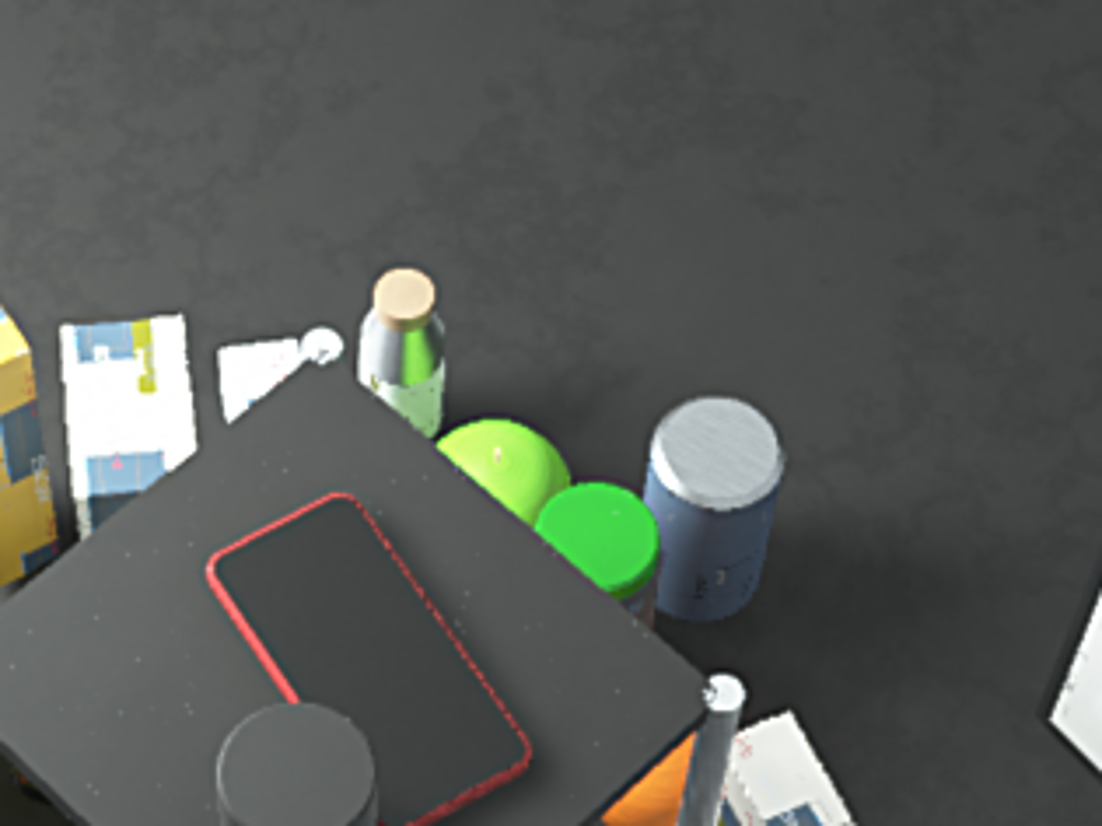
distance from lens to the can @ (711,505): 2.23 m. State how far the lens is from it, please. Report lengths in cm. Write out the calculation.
Depth = 223.0 cm (given)
Answer: 223.0 cm
